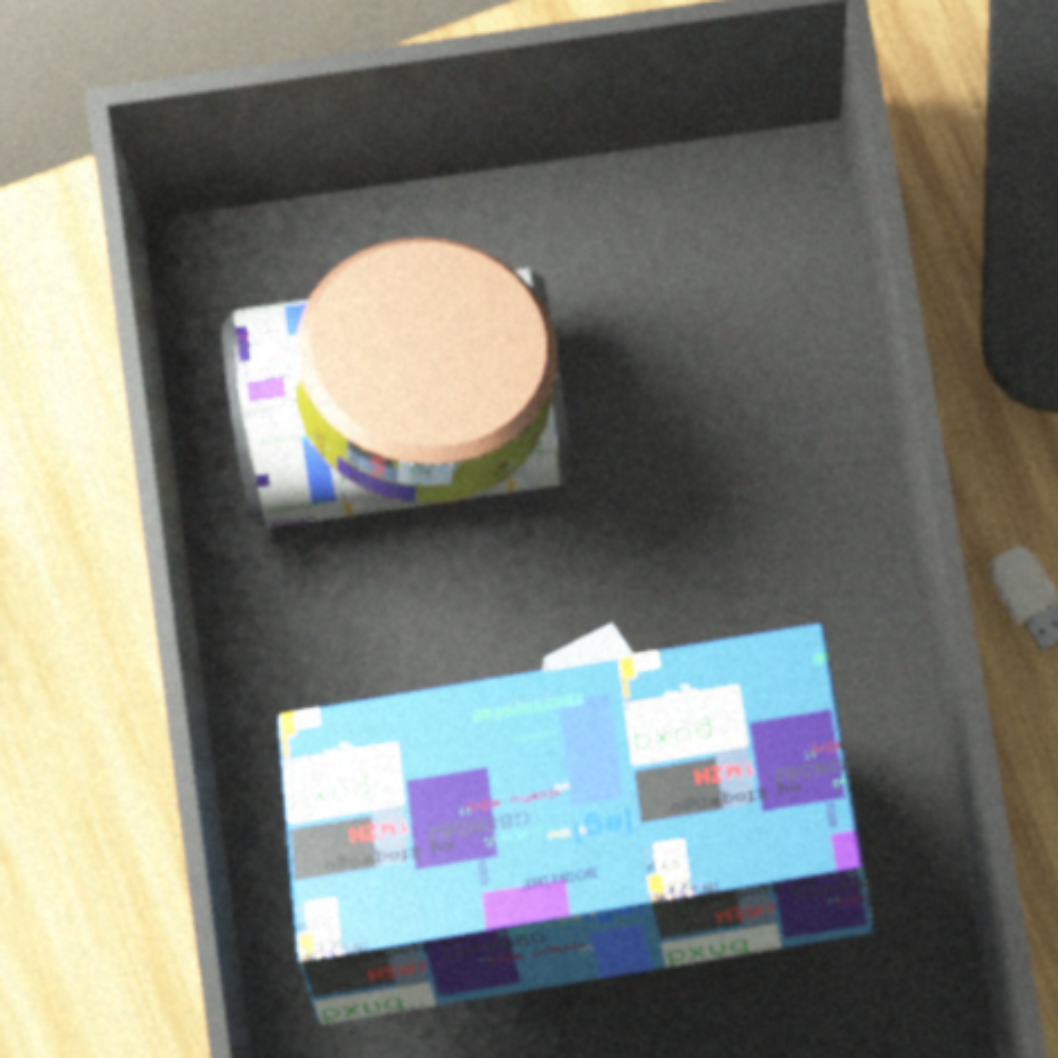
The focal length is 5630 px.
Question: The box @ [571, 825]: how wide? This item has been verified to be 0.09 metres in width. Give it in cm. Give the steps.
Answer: Physical size ≈ 9.0 cm (as stated)
There's nothing to calculate: the width is 9.0 cm.
